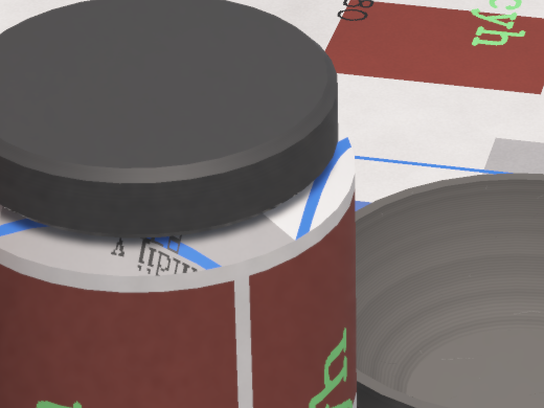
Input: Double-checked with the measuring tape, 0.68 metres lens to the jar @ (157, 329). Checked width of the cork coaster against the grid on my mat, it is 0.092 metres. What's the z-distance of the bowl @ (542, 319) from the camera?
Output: 0.869 metres.
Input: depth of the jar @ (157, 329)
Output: 0.68 metres.
